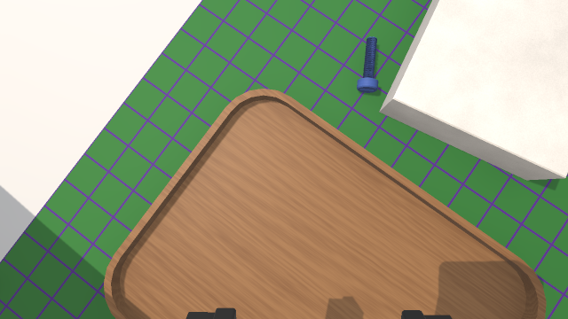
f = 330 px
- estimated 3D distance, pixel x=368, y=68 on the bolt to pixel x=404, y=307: 17.3 cm
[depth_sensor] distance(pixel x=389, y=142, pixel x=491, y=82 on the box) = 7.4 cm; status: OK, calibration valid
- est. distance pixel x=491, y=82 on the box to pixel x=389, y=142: 7.4 cm
